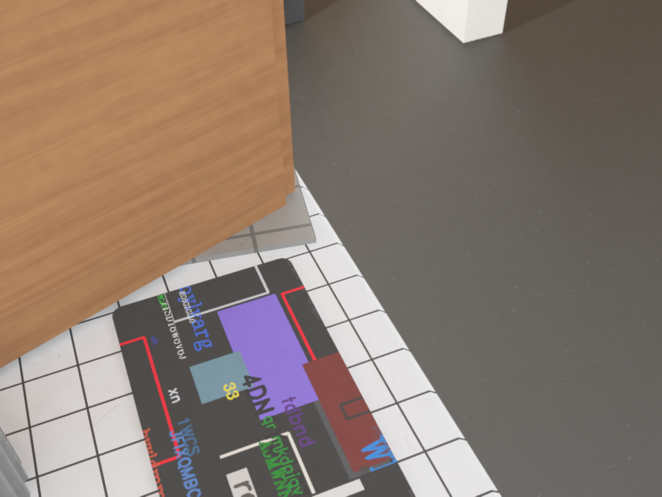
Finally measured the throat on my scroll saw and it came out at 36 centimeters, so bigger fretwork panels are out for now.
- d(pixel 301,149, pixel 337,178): 14 centimeters.
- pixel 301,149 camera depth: 179 centimeters.
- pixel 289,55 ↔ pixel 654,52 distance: 99 centimeters.
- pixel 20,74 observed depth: 15 centimeters.
